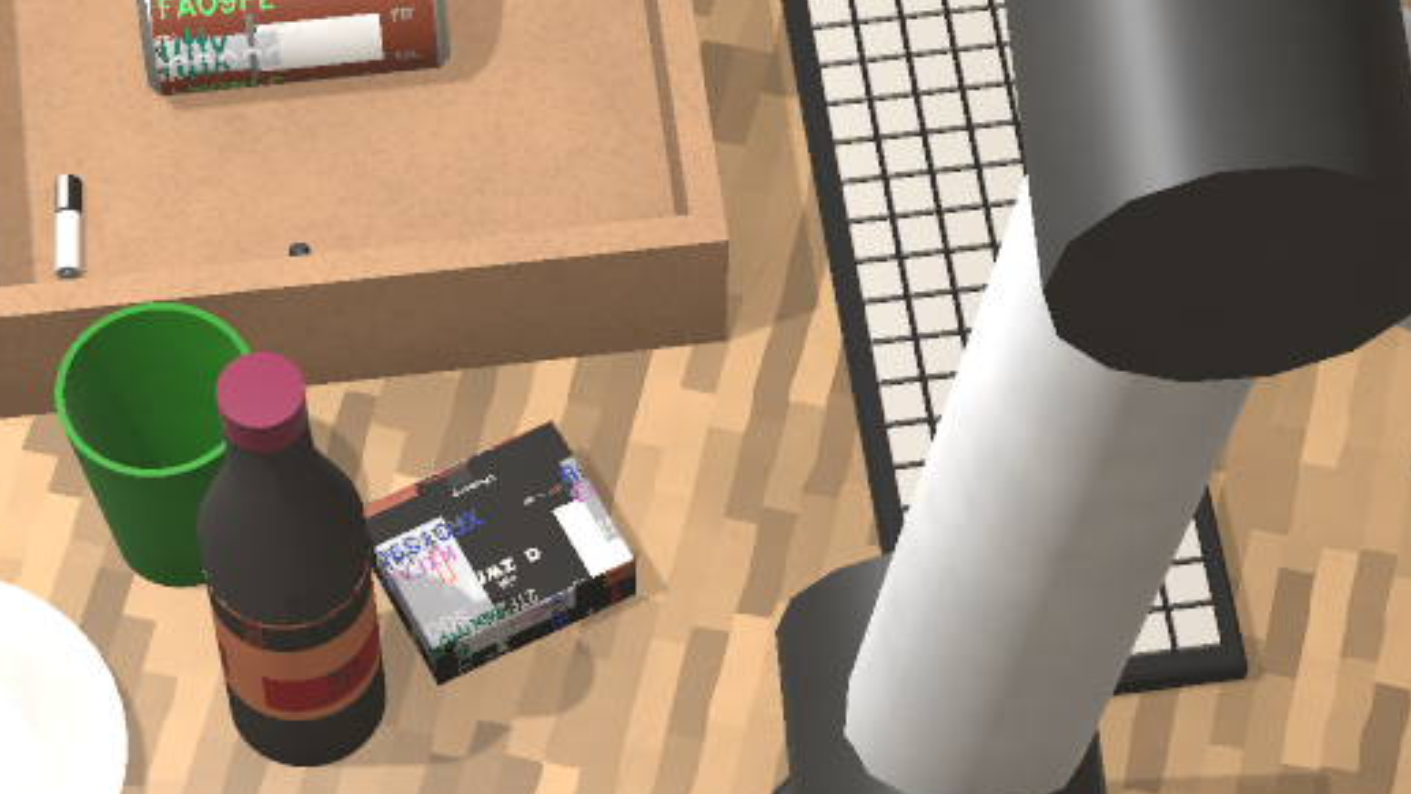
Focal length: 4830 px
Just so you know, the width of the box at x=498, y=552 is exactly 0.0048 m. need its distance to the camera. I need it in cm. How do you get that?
0.0048 m can't be right, so I'll go by the picture.
Actual span ≈ 8.9 cm
Edge pixels: (390, 600), (600, 503)
Span in pixels = √((600 − 390)² + (600 − 503)²) = 231 px
Depth = focal length × actual span ÷ span in pixels = 4830 × 8.9 ÷ 231 = 186.1 cm
